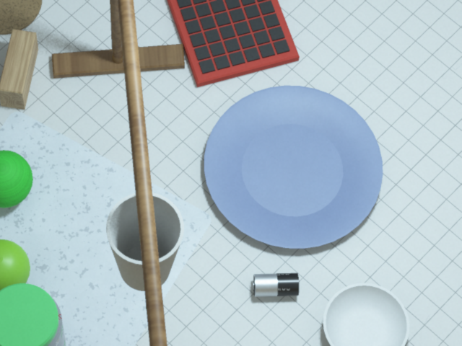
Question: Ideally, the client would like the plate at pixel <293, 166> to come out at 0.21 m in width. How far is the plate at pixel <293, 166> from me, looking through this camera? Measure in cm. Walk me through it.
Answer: True size ≈ 20.8 cm
Edges: (204, 167), (382, 167)
Size in pixels = 382 - 204 = 178 px
Focal length ≈ 1480 px
Depth = focal length × true size / size in pixels = 1480 × 20.8 / 178 = 172.9 cm
